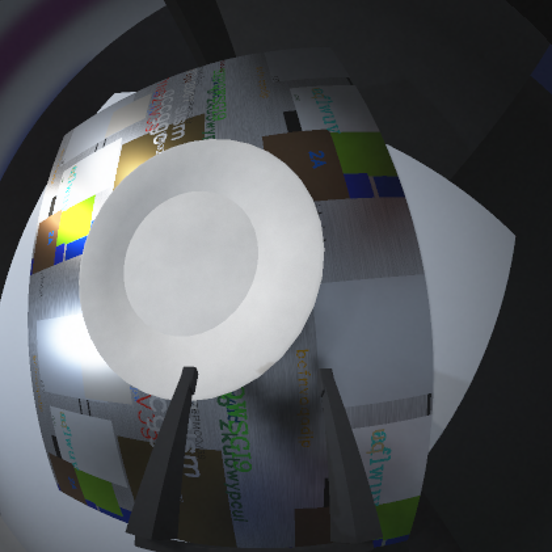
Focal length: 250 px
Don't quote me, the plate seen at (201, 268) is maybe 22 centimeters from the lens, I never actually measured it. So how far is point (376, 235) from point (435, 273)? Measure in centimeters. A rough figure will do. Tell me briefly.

That's roughly 6 centimeters.

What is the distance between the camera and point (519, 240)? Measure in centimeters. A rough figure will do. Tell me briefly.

Roughly 95 centimeters.

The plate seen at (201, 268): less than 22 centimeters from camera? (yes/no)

Yes.

